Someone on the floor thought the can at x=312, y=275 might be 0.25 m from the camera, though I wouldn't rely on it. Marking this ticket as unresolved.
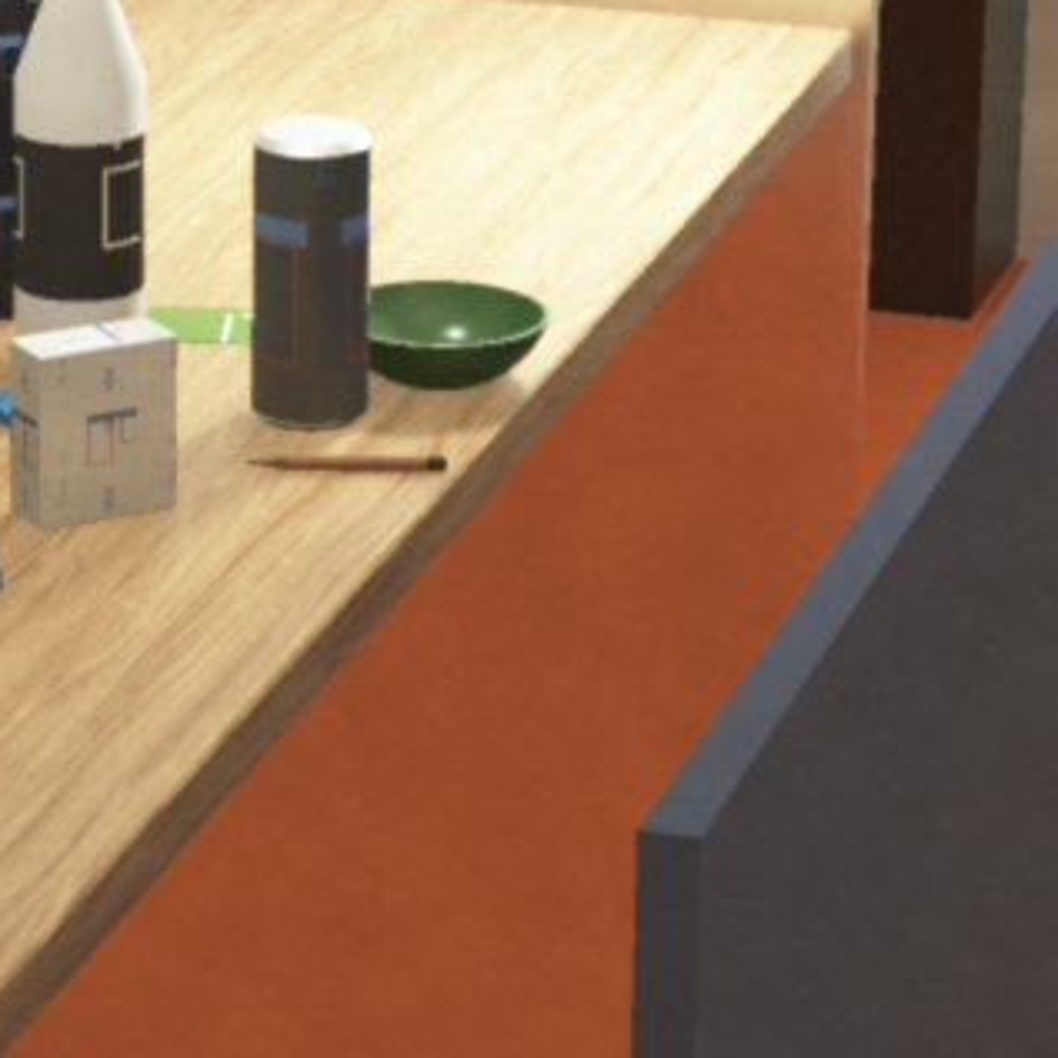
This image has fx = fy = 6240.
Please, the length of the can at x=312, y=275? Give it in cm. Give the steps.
Depth ≈ 279.1 cm
Edge pixels: (310, 118), (310, 428)
Size in the image = 428 - 118 = 310 px
True size = depth × size in the image / focal length = 279.1 × 310 / 6240 = 13.9 cm
